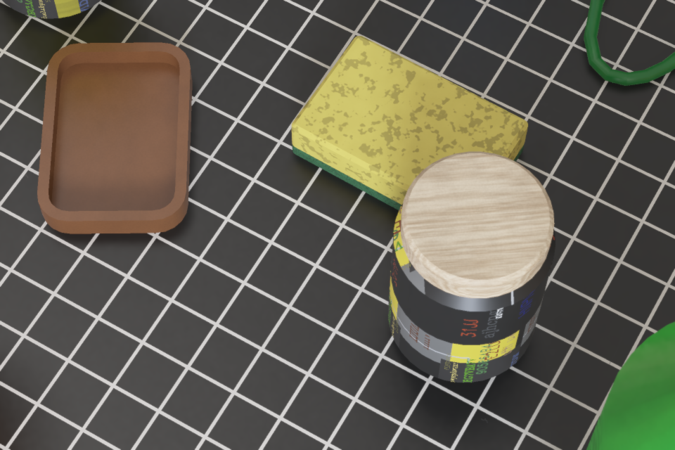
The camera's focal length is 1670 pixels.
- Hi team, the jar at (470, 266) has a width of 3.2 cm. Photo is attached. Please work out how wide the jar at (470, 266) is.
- 3.2 cm
